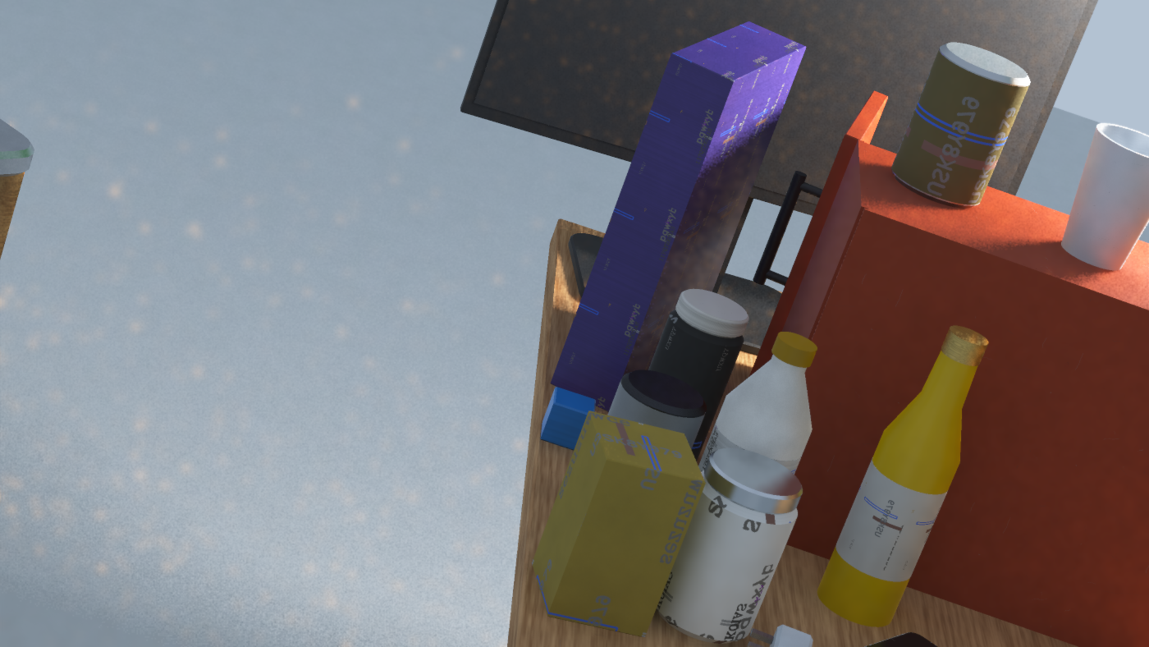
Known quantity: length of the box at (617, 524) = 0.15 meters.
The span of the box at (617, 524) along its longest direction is 0.15 meters.
